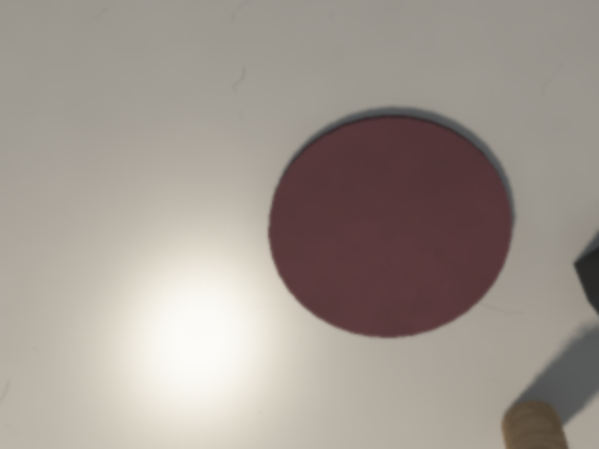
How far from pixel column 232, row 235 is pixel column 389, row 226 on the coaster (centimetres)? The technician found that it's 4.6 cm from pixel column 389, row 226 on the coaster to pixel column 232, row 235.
4.6 cm
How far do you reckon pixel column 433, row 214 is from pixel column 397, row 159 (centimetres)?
2 cm
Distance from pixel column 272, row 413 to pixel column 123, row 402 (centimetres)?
4.8 cm
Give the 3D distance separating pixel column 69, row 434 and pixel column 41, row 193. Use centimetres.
8.5 cm
